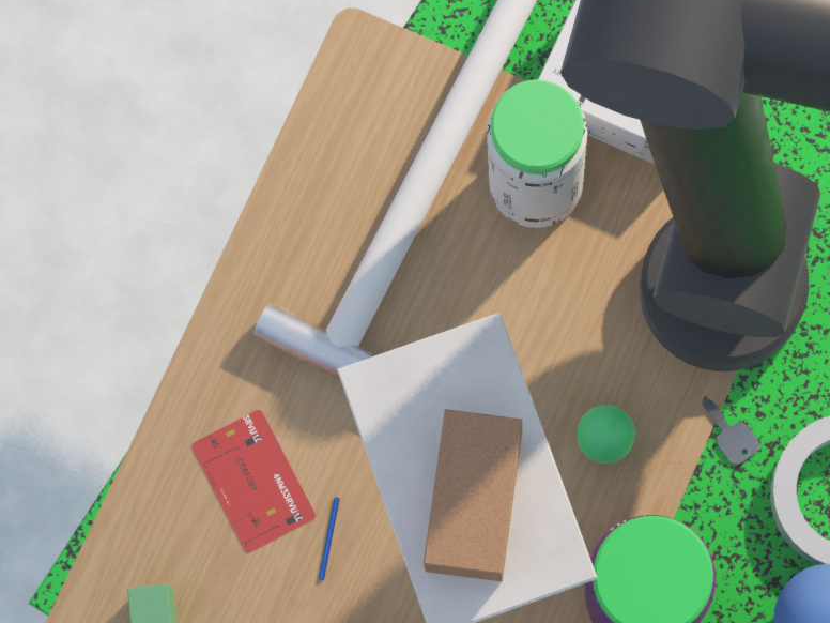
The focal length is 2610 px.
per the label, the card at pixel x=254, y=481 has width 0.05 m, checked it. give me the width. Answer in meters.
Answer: 0.05 m.
